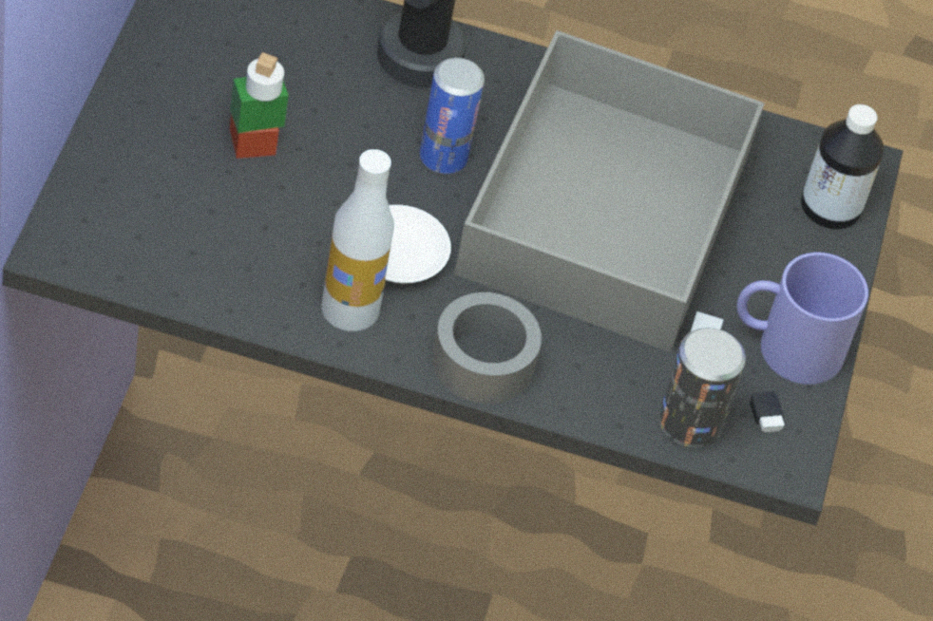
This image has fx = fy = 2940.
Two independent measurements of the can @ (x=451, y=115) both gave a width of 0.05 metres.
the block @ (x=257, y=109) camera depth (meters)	2.96
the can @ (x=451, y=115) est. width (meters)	0.05
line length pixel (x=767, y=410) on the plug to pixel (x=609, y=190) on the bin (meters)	0.31
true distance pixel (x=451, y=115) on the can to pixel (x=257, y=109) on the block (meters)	0.2
